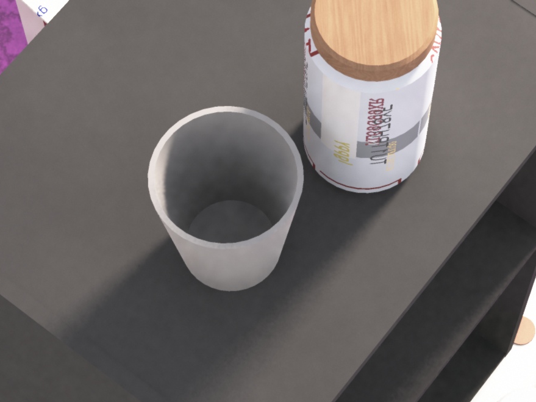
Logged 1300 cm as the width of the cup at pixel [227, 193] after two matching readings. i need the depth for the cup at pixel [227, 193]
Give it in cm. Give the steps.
1300 cm can't be right, so I'll go by the picture.
Physical span ≈ 7.5 cm
Edges: (149, 169), (292, 219)
Span in pixels = √((292 - 149)² + (219 - 169)²) = 151 px
Focal length ≈ 1910 px
Depth = focal length · physical span / span in pixels = 1910 · 7.5 / 151 = 94.9 cm
